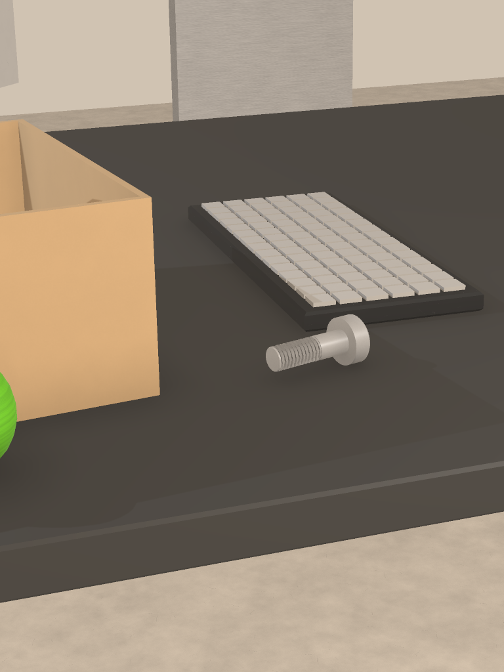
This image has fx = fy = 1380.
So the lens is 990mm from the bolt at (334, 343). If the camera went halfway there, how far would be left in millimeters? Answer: 495mm
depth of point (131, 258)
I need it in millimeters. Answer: Approx. 920mm
